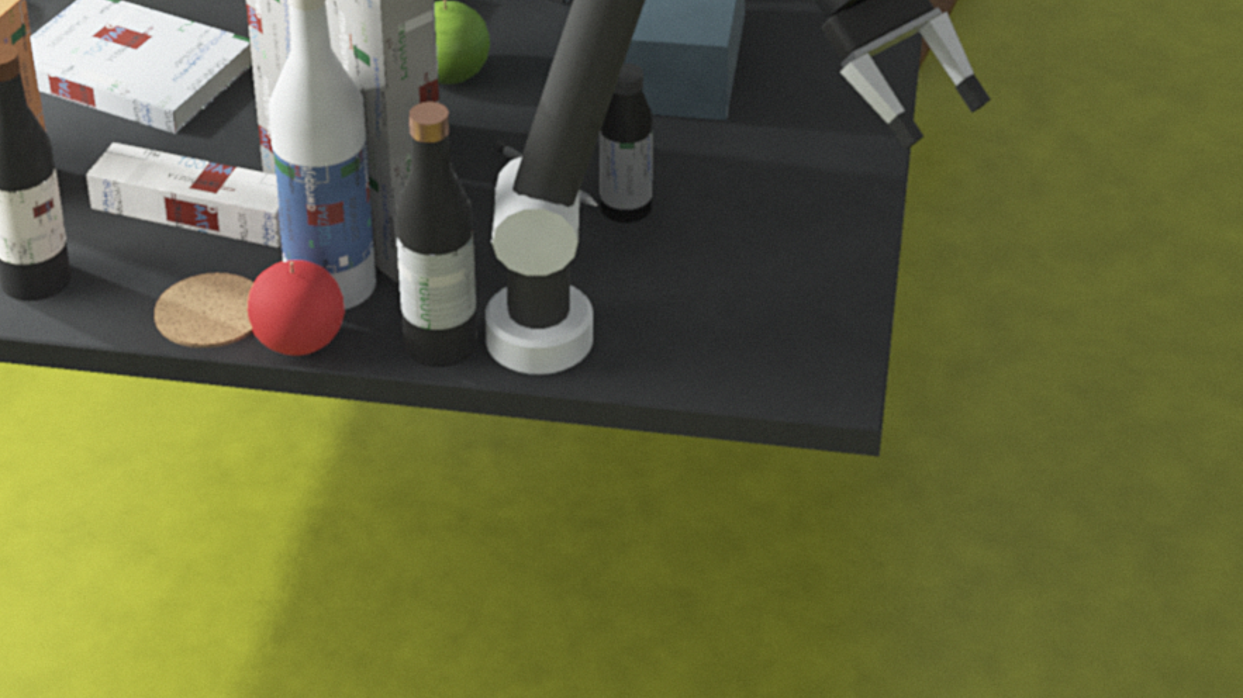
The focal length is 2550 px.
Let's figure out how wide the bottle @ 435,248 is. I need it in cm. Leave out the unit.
6

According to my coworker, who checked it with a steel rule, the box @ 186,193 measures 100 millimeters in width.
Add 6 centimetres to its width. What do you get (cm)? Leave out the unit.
16

